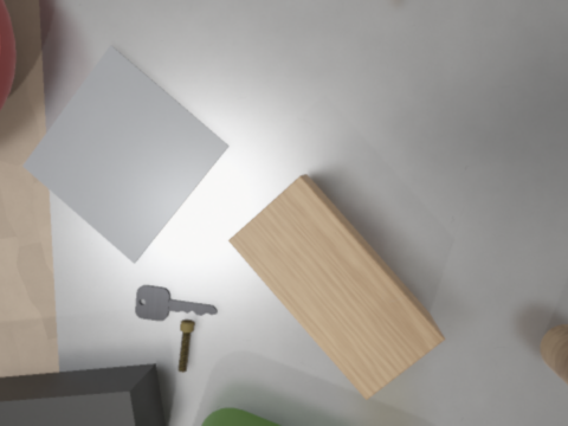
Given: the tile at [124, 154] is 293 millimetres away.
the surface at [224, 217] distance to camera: 293 millimetres.
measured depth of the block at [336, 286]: 245 millimetres.
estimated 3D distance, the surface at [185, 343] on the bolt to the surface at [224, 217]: 75 millimetres.
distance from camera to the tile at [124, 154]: 293 millimetres.
